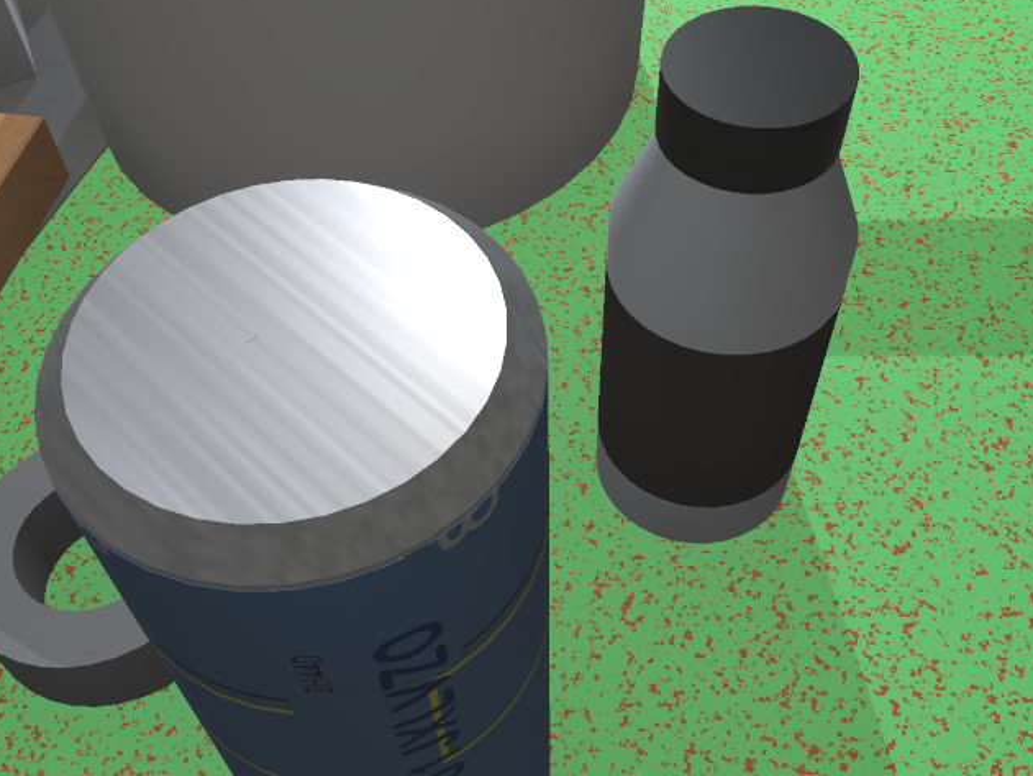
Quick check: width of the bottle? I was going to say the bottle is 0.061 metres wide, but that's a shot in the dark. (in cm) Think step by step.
Distance ≈ 20.2 cm
Opposite edges: (609, 241), (839, 305)
Apparent size = √((839 - 609)² + (305 - 241)²) = 239 px
Focal length ≈ 1170 px
Physical size = distance × apparent size / focal length = 20.2 × 239 / 1170 = 4.1 cm
